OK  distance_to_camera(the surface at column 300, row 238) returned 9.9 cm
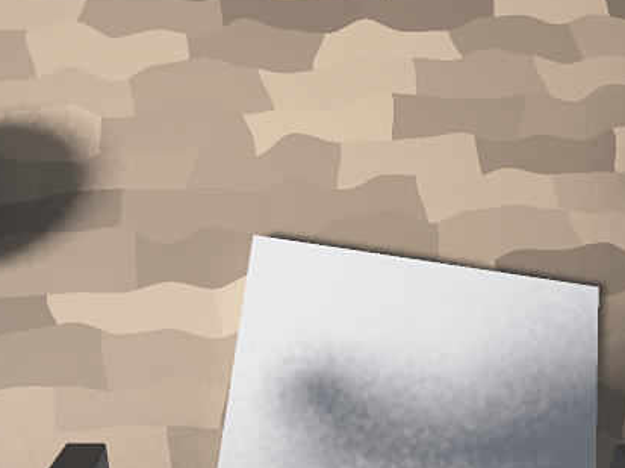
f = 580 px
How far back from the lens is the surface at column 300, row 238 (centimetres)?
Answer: 9.9 cm.
